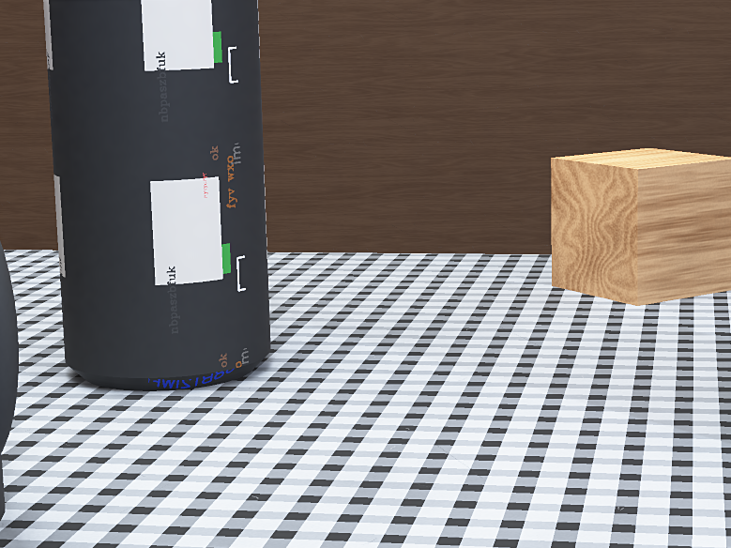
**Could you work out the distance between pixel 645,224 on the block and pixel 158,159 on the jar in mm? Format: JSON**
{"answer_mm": 224}

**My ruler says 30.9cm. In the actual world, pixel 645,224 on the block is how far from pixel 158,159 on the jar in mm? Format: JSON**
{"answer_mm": 309}

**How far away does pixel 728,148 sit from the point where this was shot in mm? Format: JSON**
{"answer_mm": 4832}

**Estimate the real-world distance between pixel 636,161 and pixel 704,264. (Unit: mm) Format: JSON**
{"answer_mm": 71}

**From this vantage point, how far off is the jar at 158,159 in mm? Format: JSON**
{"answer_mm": 721}

